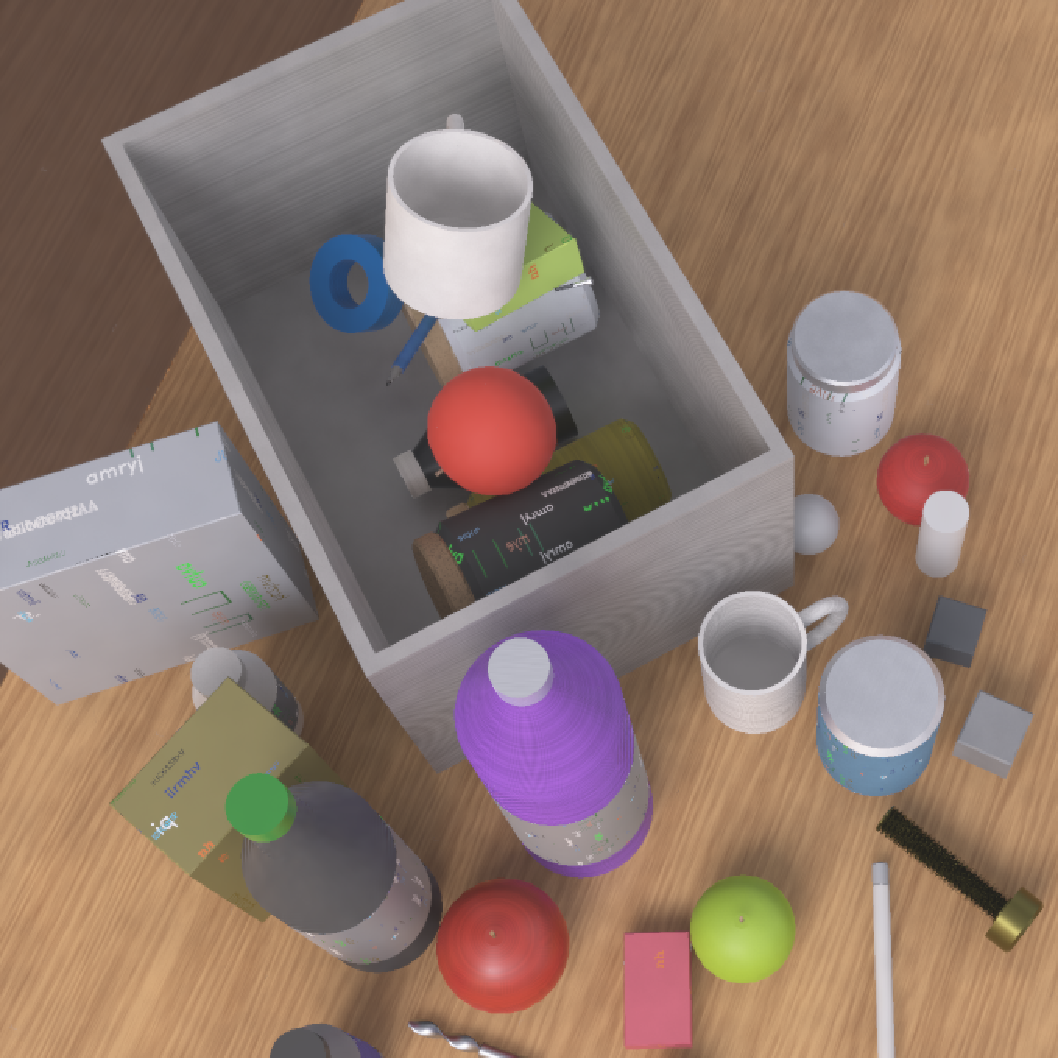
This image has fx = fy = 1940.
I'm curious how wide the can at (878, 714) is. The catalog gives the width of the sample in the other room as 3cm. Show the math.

Distance ≈ 113.1 cm
Opposite edges: (818, 715), (940, 715)
Size in the image = 940 − 818 = 122 px
Real size = distance × size in the image ÷ focal length = 113.1 × 122 ÷ 1940 = 7.1 cm
